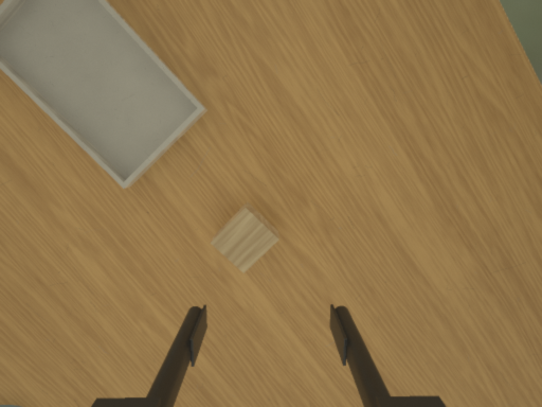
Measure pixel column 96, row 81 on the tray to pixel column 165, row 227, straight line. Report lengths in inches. 4.3 in
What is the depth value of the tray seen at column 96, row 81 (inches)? 8.1 in
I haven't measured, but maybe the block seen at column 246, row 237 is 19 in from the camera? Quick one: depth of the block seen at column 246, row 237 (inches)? 8.3 in
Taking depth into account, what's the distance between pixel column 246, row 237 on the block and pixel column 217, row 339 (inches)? 3.8 in
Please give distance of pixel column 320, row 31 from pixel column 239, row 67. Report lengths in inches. 2.3 in
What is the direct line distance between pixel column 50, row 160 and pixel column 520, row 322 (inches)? 14.9 in
